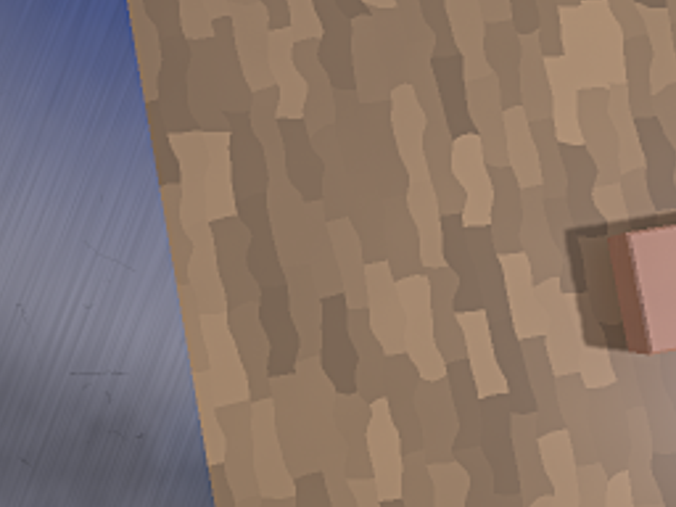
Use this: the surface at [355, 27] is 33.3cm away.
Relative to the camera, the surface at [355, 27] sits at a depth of 33.3cm.
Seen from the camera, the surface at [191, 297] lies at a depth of 32.6cm.
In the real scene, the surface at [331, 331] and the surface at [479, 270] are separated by 6.2cm, point to point.
